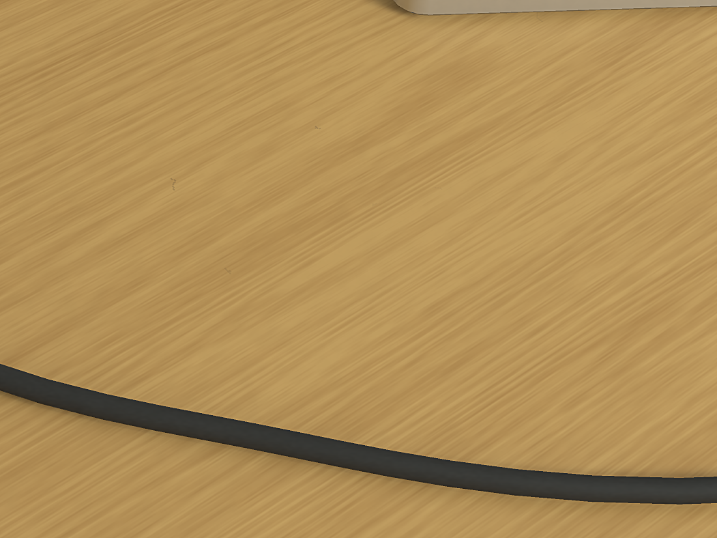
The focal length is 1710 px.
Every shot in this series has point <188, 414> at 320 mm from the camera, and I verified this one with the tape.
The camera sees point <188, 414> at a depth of 320 mm.
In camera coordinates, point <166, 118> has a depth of 378 mm.
